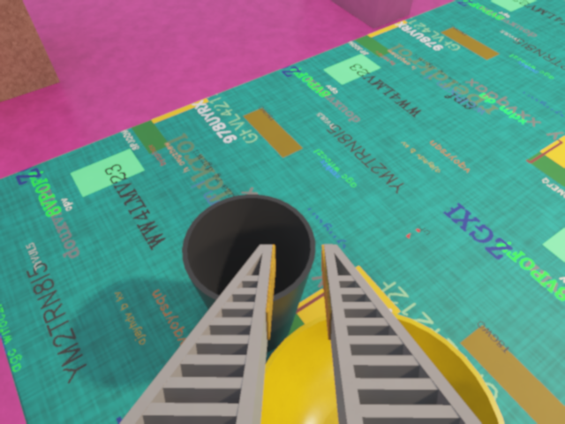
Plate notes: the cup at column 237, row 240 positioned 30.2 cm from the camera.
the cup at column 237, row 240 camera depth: 30.2 cm
